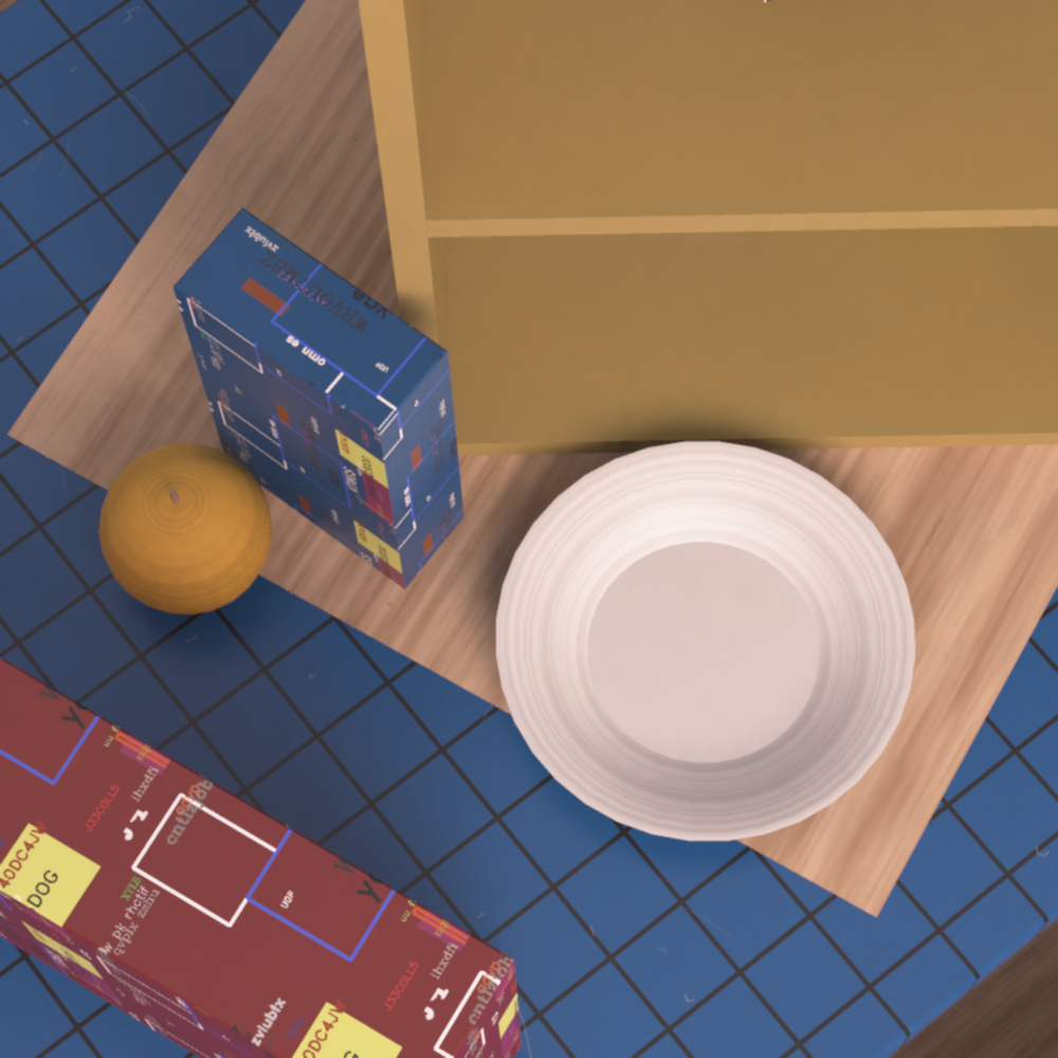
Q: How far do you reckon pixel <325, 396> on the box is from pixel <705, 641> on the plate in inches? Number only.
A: 8.1
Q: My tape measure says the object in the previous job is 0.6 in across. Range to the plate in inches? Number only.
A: 41.8
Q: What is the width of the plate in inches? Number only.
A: 6
